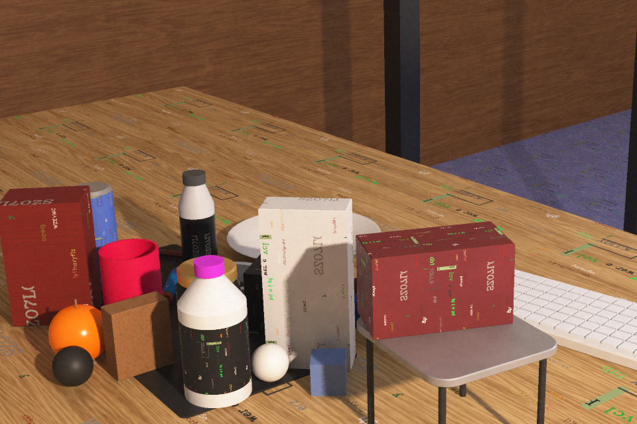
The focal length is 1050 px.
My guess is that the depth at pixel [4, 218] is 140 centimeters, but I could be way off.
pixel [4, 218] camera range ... 120.4 centimeters.
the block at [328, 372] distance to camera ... 106.4 centimeters.
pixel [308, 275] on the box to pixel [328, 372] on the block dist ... 10.1 centimeters.
